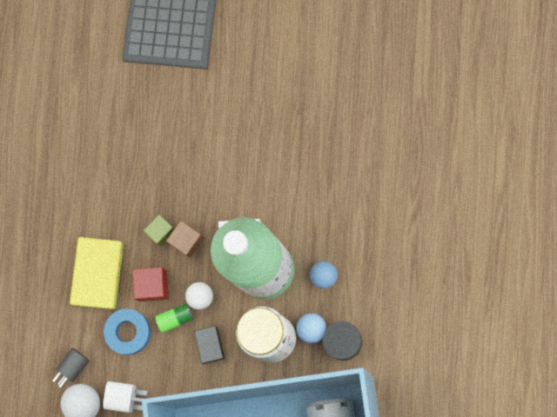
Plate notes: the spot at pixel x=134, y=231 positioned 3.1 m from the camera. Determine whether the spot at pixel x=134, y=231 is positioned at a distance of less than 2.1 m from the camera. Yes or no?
no
